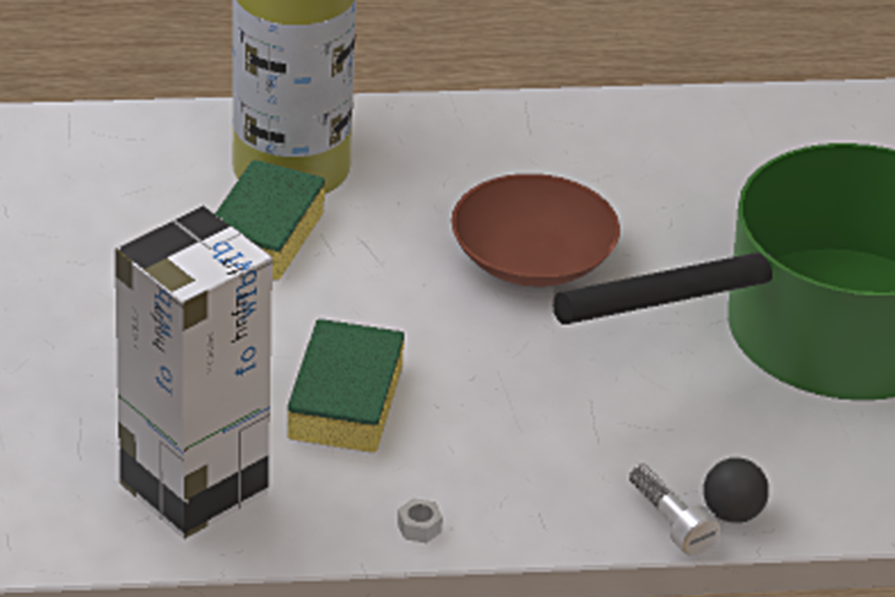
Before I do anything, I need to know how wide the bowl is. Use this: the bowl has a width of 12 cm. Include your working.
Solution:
Physical size = 12.0 cm (as stated)
Answer: 12.0 cm
